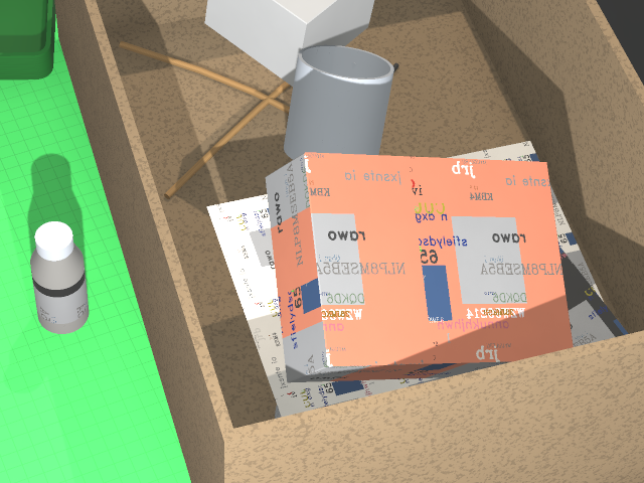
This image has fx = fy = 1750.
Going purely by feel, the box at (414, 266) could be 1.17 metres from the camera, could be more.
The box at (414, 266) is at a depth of 1.26 metres.
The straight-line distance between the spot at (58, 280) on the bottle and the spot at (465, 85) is 0.46 metres.
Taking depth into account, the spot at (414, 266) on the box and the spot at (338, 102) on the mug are 0.2 metres apart.
